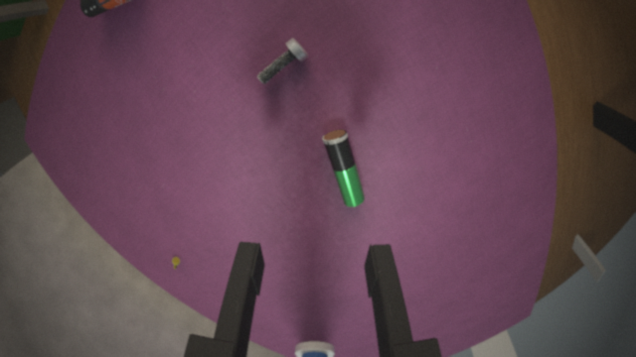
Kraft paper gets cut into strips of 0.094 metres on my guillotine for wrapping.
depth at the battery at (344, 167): 0.203 metres
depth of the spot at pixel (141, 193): 0.247 metres
